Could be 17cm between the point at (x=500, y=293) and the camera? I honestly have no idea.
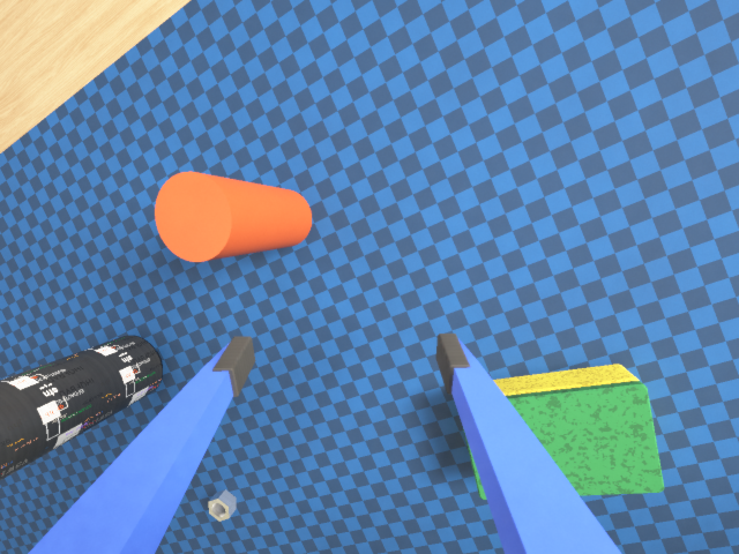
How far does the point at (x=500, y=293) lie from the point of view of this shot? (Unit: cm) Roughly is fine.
~21cm

